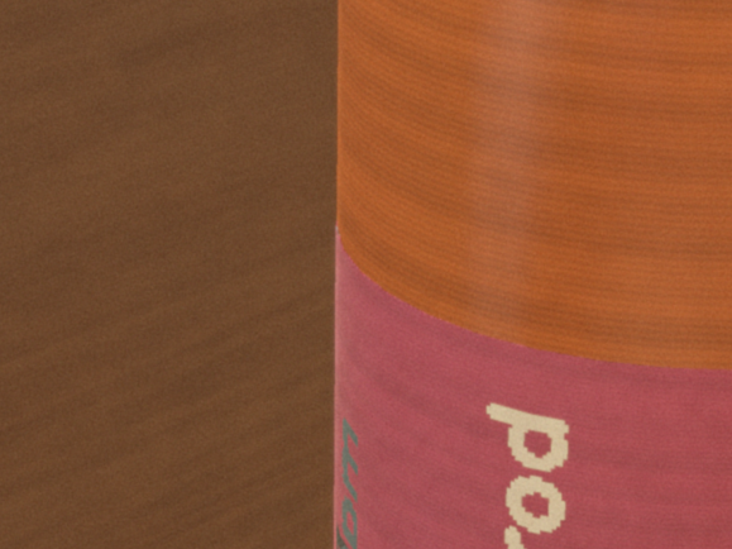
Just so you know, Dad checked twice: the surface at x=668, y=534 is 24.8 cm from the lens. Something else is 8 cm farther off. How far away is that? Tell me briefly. That would be 32.8 cm.
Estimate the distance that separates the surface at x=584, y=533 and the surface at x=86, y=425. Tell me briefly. From the surface at x=584, y=533 to the surface at x=86, y=425 it is 68.1 cm.
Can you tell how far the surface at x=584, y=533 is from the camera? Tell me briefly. The camera sees the surface at x=584, y=533 at a depth of 25 cm.
